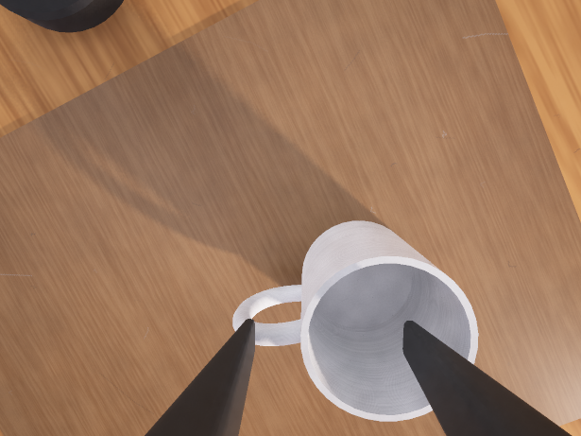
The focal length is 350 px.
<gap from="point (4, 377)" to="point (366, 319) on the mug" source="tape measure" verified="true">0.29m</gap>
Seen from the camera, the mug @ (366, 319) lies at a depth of 0.257m.
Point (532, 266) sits 0.25m from the camera.
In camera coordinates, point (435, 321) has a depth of 0.203m.
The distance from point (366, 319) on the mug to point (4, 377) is 0.29m.
